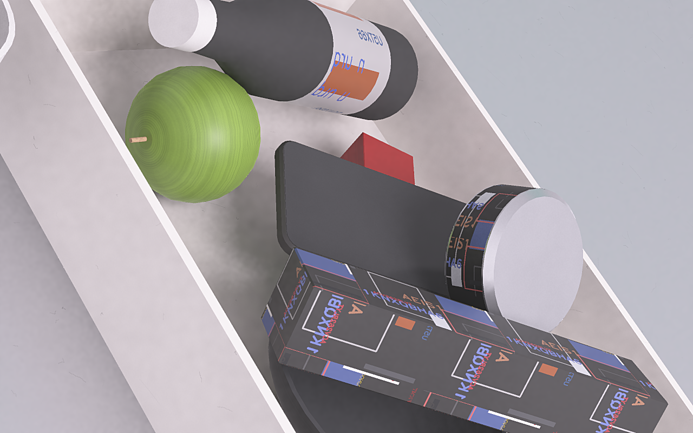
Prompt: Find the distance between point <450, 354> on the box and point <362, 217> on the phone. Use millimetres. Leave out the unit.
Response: 128

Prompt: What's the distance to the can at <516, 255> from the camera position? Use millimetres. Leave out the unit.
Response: 828

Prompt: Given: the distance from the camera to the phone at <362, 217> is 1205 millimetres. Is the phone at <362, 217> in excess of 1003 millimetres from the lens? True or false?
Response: True

